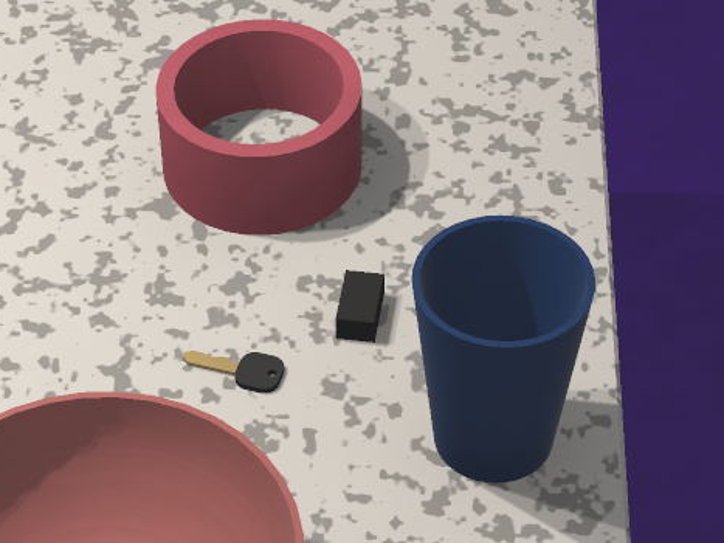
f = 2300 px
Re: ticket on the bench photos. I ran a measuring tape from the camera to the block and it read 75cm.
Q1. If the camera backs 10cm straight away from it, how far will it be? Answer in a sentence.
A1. That would be 85cm.

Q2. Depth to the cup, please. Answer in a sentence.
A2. The camera sees the cup at a depth of 71cm.

